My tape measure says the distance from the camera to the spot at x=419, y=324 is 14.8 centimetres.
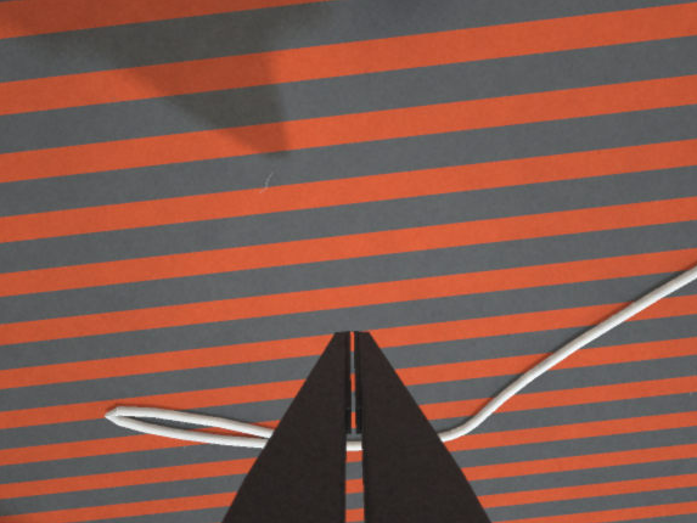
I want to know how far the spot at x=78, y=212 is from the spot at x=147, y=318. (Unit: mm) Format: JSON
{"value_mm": 41}

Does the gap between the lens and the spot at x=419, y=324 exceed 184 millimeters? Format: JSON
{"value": false}

